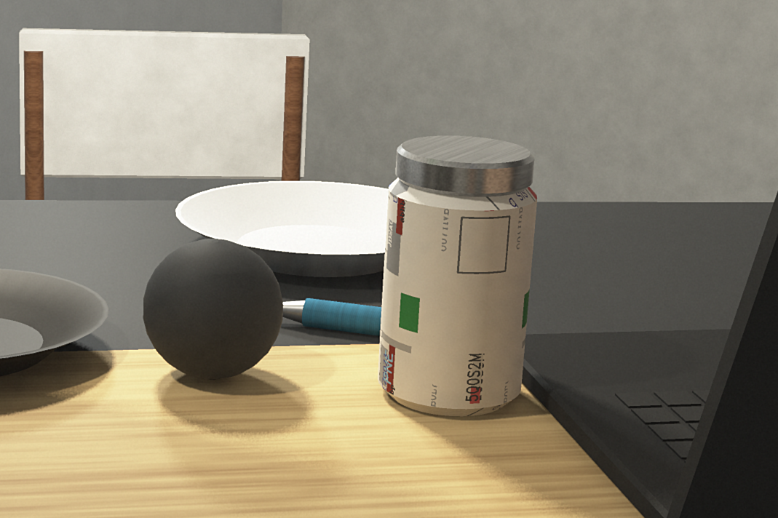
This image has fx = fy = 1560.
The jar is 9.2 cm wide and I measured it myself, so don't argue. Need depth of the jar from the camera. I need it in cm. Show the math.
Physical span ≈ 9.2 cm (given)
Opposite edges: (383, 271), (529, 280)
Apparent span = √((529 − 383)² + (280 − 271)²) = 146 px
Distance = focal length × physical span ÷ apparent span = 1560 × 9.2 ÷ 146 = 98.3 cm
